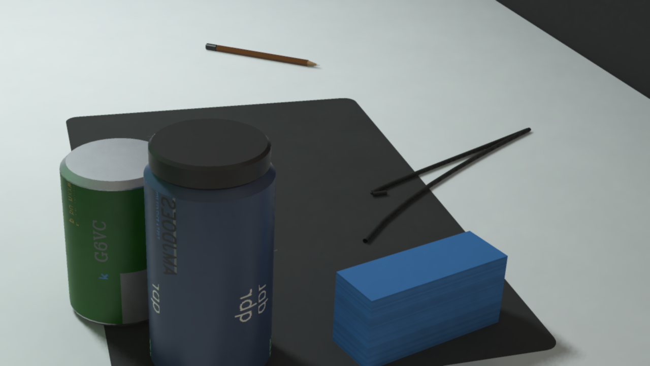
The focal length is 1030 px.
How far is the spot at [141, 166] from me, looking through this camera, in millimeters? 667
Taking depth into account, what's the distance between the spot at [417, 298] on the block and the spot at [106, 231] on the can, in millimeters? 205
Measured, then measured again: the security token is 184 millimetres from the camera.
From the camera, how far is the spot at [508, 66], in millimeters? 1198
